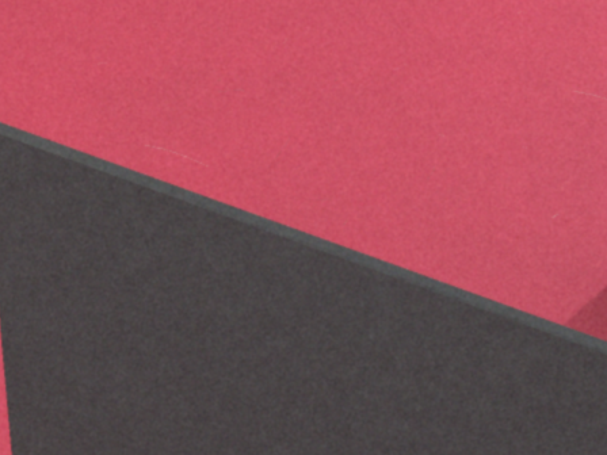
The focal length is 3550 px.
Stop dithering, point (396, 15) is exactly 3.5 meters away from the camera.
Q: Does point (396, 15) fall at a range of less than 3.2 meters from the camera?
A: No.
